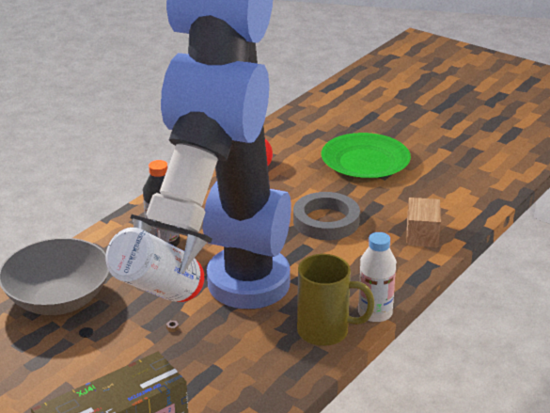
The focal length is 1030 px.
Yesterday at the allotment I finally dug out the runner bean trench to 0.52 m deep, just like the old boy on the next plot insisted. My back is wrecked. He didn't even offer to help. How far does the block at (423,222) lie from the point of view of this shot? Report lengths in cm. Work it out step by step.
True size ≈ 8.0 cm
Endpoints: (424, 198), (424, 246)
Size in pixels = 246 - 198 = 48 px
Distance = focal length × true size / size in pixels = 1030 × 8.0 / 48 = 171.7 cm
